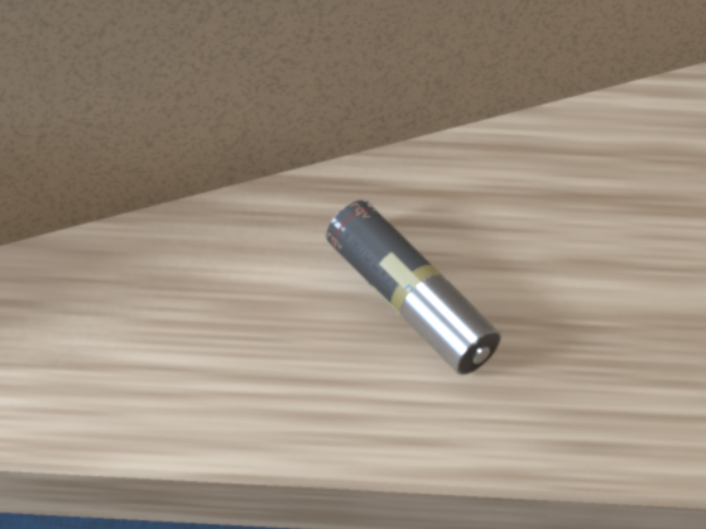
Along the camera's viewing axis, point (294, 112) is 663 millimeters out.
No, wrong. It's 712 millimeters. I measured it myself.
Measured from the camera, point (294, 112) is 712 millimeters away.
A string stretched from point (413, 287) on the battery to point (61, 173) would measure 125 millimeters.
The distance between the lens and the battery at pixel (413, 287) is 683 millimeters.
